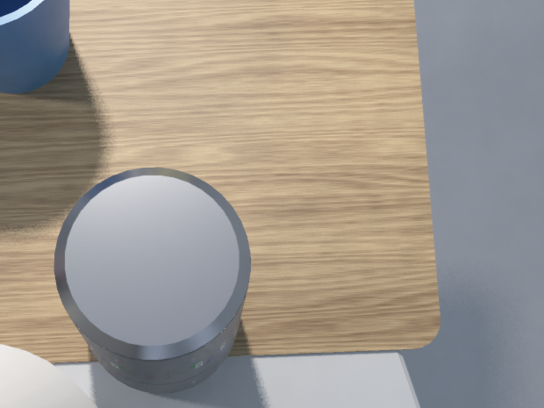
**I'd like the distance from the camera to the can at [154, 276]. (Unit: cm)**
The camera is 37.9 centimetres from the can at [154, 276].

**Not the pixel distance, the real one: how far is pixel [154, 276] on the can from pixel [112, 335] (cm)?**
Approximately 2.4 centimetres.

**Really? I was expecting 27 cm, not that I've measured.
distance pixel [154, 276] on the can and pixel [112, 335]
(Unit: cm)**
They're about 2.4 centimetres apart.

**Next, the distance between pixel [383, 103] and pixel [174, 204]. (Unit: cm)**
They're about 17.3 centimetres apart.

